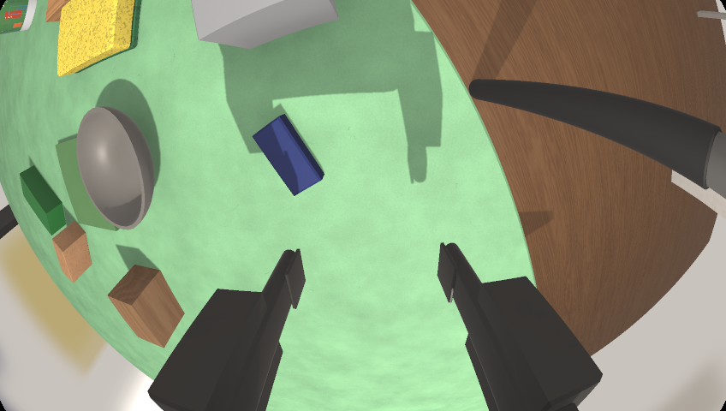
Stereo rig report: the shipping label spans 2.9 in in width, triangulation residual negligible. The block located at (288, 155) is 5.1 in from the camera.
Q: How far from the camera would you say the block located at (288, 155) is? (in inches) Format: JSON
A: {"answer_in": 5.1}
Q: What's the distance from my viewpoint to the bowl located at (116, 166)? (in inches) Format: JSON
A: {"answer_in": 5.5}
